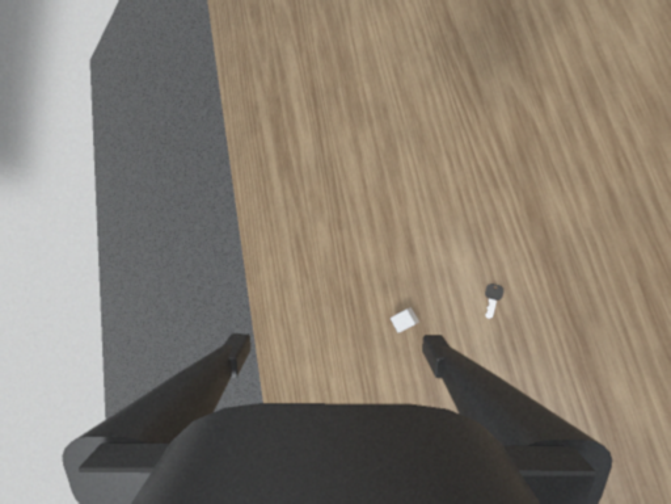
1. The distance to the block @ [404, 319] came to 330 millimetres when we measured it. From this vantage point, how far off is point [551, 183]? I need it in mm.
268 millimetres
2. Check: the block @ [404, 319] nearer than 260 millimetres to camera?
no
